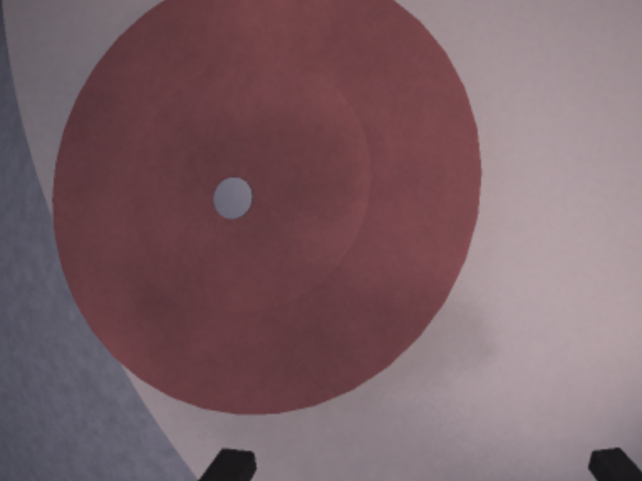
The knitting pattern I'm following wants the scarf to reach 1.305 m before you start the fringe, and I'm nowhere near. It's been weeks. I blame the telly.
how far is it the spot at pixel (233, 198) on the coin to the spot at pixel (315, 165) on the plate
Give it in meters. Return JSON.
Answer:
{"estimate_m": 0.042}
